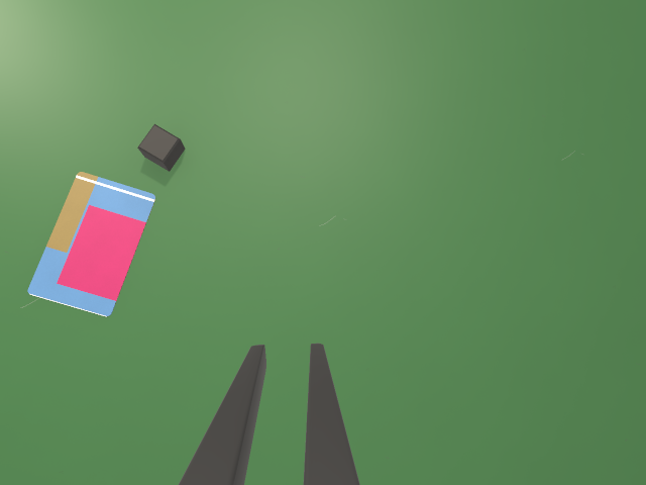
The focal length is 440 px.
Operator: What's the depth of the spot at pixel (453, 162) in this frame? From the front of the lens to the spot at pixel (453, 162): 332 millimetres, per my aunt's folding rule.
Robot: 332 millimetres
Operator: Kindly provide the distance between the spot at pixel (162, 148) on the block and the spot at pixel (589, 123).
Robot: about 327 millimetres
